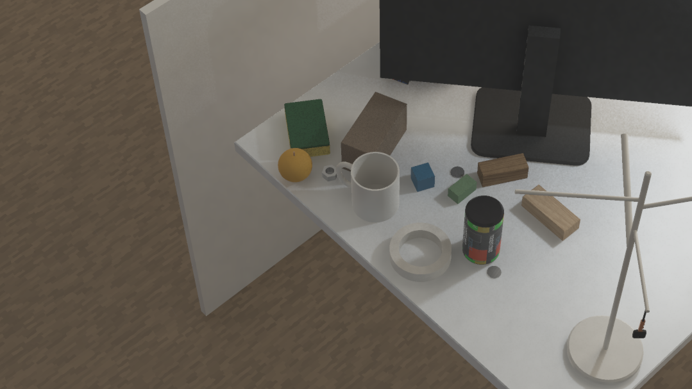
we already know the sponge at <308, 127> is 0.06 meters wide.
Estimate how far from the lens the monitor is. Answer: 1.97 meters
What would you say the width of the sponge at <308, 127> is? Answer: 0.06 meters
